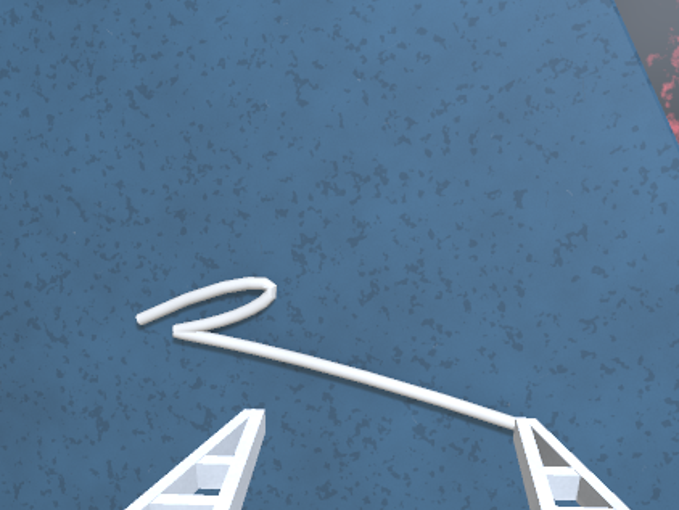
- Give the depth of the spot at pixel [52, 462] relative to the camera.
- Roughly 0.431 m.
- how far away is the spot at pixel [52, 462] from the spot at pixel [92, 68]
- Roughly 0.23 m.
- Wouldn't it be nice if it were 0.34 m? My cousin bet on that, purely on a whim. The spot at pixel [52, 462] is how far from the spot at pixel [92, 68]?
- Roughly 0.23 m.
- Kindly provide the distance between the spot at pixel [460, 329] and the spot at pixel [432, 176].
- Roughly 0.08 m.
